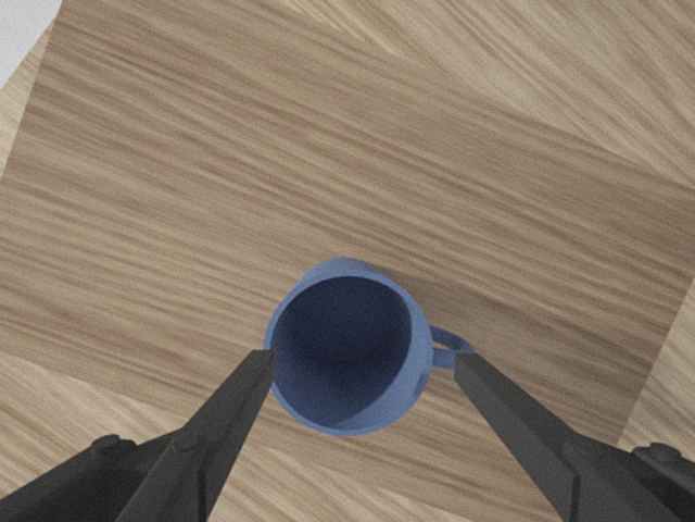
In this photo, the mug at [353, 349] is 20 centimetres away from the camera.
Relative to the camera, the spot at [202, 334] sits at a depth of 19.9 centimetres.
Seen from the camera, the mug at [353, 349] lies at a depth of 20 centimetres.
